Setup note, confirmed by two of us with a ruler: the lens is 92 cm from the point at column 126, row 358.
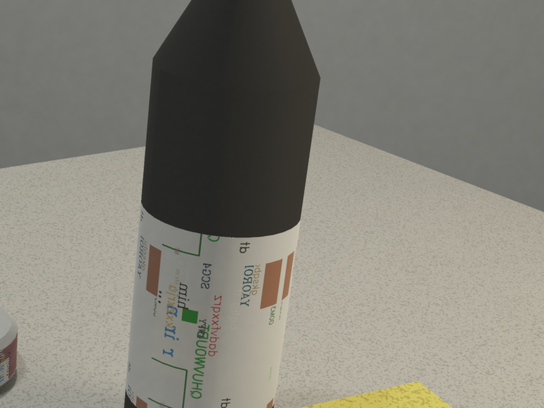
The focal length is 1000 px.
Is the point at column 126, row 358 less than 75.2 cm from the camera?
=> Nope.
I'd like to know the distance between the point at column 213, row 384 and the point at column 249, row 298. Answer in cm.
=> 7.1
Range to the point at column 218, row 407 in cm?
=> 72.5
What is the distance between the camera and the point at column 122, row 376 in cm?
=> 88.9
